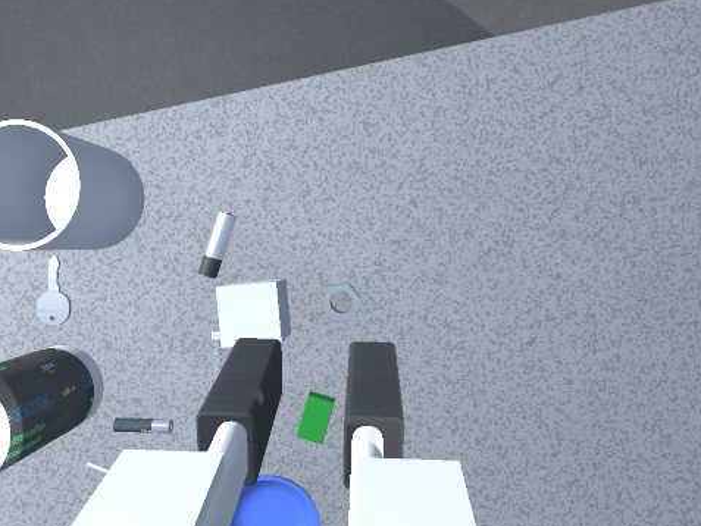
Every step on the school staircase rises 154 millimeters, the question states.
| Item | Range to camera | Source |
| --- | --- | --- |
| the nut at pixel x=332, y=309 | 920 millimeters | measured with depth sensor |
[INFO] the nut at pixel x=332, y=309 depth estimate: 920 millimeters.
